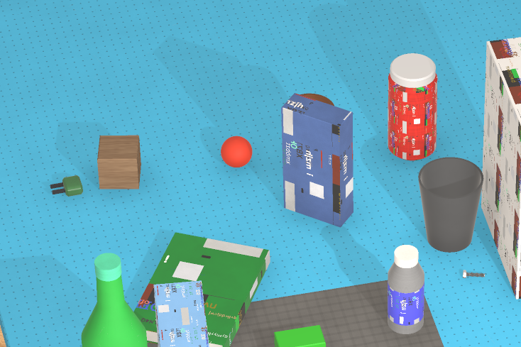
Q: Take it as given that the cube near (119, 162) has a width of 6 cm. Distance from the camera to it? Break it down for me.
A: True size ≈ 6.0 cm (given)
Edge pixels: (97, 162), (140, 162)
Size in pixels = 140 - 97 = 43 px
Focal length ≈ 2780 px
Distance from the camera = focal length × true size / size in pixels = 2780 × 6.0 / 43 = 387.9 cm
